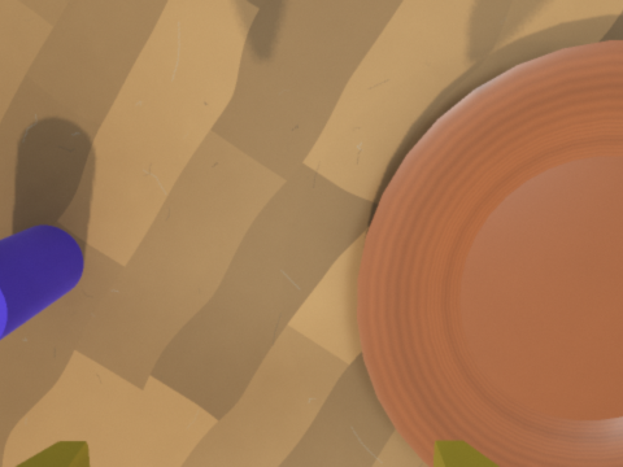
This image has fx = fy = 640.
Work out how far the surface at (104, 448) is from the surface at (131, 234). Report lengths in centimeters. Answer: 9.1 cm.
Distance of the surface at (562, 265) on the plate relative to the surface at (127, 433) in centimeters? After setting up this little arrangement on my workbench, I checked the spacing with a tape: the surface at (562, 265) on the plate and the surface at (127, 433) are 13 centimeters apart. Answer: 13 cm.
